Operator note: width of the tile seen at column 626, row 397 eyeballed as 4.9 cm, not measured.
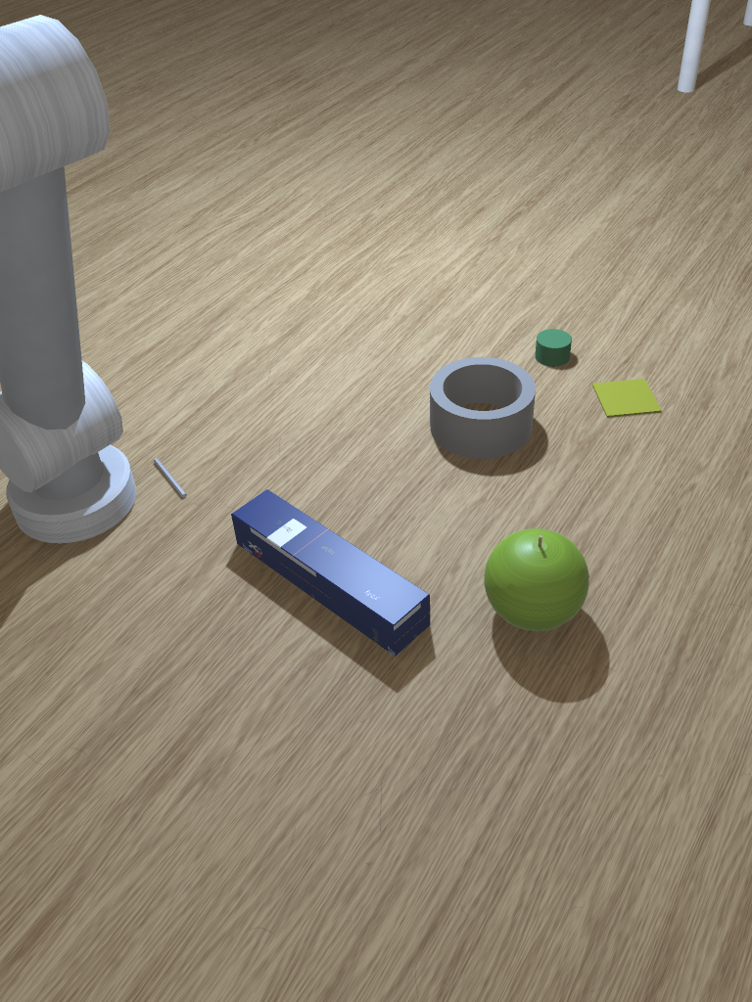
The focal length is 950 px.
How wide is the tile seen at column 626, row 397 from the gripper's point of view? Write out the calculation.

Depth ≈ 96.4 cm
Edges: (600, 400), (653, 395)
Span in pixels = √((653 - 600)² + (400 - 395)²) = 53 px
Physical span = depth × span in pixels / focal length = 96.4 × 53 / 950 = 5.4 cm
